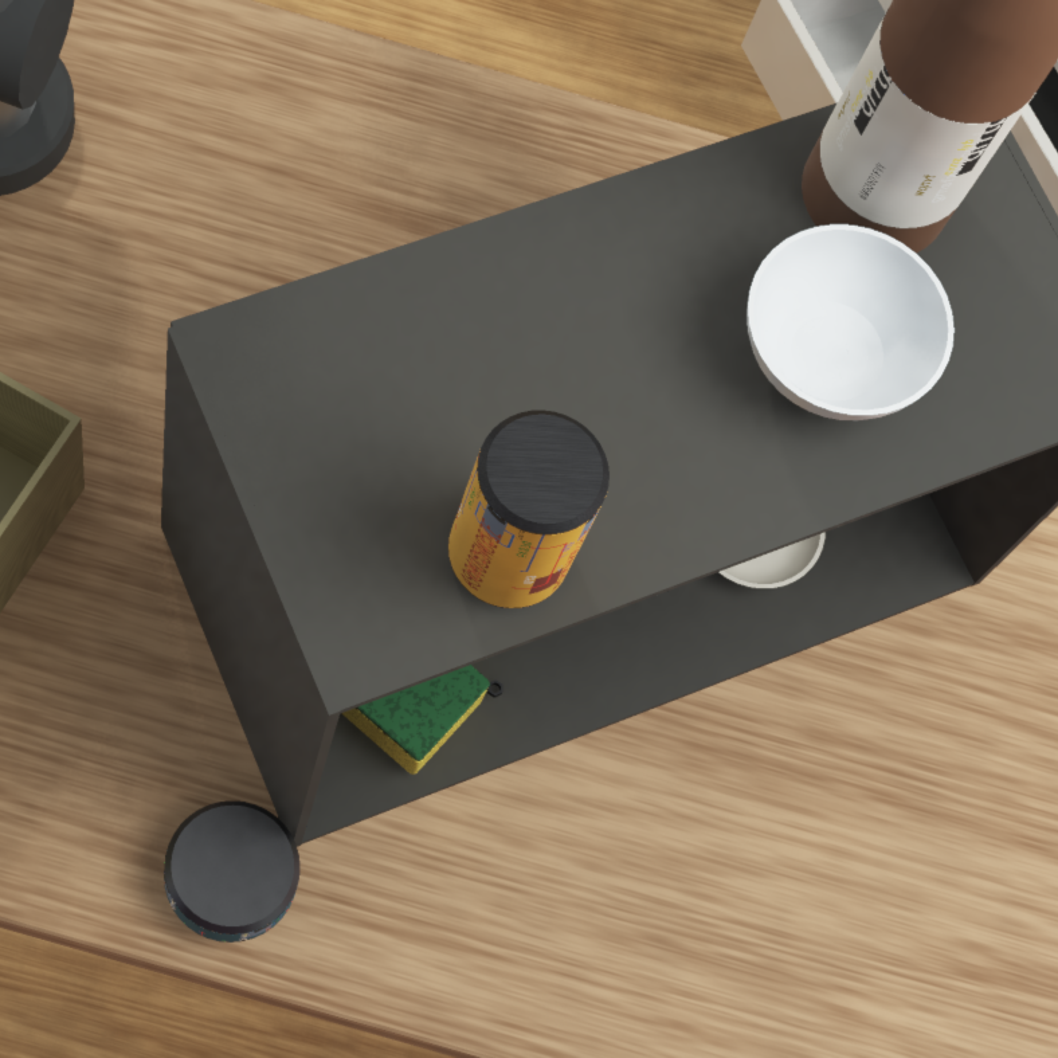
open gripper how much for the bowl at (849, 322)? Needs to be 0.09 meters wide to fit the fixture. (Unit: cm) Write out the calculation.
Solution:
Distance ~ 132.4 cm
Opposite edges: (748, 322), (952, 322)
Span in the image = 952 - 748 = 204 px
Focal length ~ 2380 px
Real span = distance * span in the image / focal length = 132.4 * 204 / 2380 = 11.3 cm
